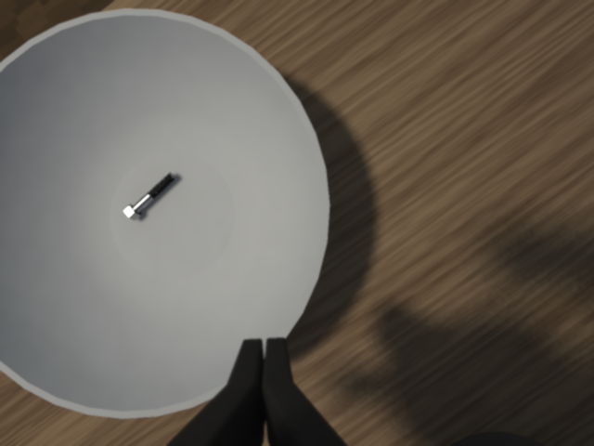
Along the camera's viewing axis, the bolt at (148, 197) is 18.4 centimeters out.
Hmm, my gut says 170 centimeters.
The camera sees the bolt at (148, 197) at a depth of 18.4 centimeters.
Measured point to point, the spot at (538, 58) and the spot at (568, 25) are 2.3 centimeters apart.
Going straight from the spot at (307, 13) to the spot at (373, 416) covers 22.5 centimeters.
